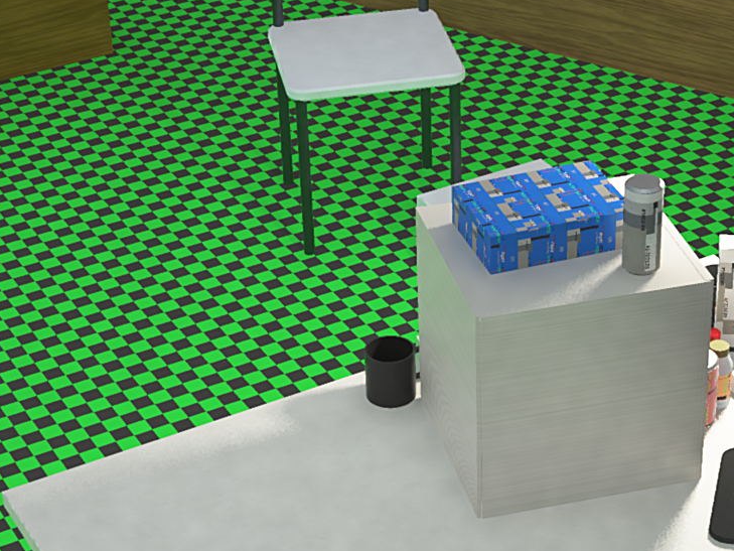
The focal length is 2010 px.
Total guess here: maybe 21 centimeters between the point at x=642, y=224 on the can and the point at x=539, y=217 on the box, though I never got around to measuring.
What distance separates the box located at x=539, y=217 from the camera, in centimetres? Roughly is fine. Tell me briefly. 277 centimeters.
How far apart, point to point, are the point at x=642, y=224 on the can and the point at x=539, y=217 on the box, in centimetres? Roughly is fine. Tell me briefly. Around 15 centimeters.
